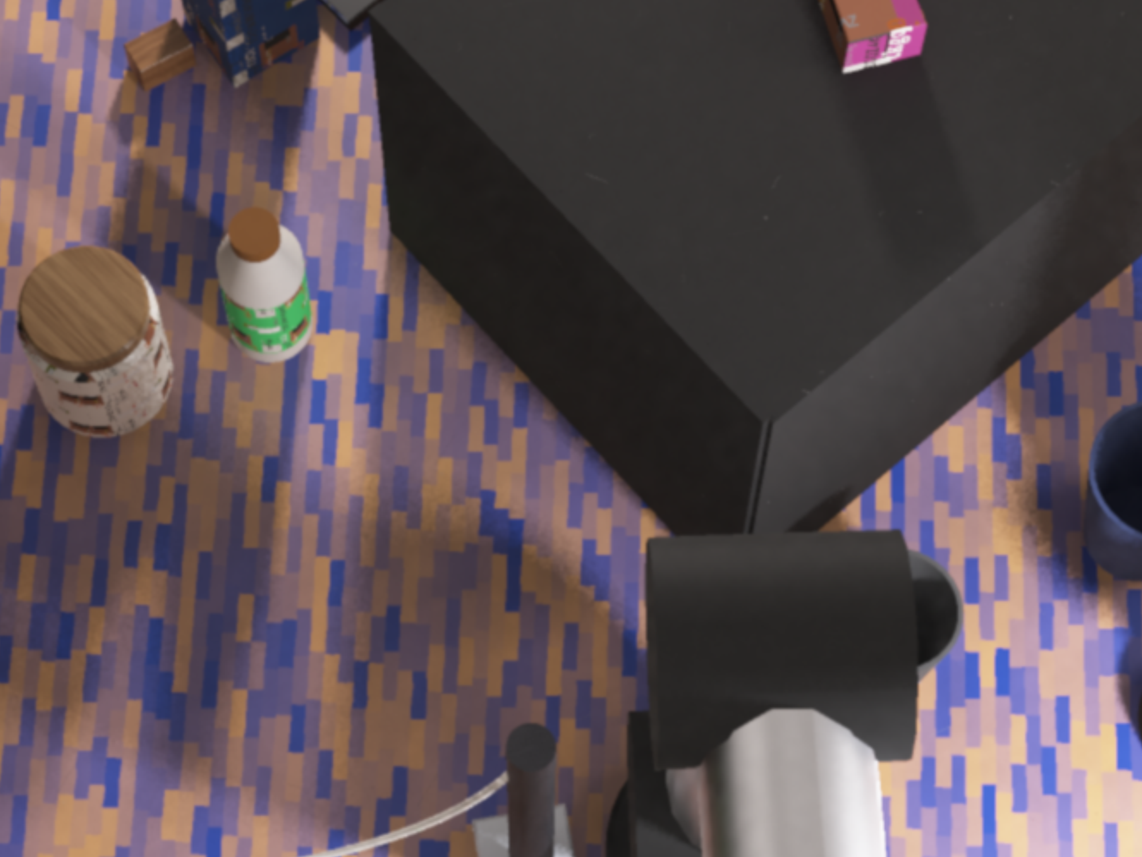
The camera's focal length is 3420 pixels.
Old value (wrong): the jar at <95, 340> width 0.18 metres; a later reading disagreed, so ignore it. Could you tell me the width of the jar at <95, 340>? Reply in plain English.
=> The jar at <95, 340> measures 0.08 metres across.
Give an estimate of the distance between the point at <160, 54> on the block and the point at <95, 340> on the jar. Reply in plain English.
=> Measured point to point, the point at <160, 54> on the block and the point at <95, 340> on the jar are 0.25 metres apart.
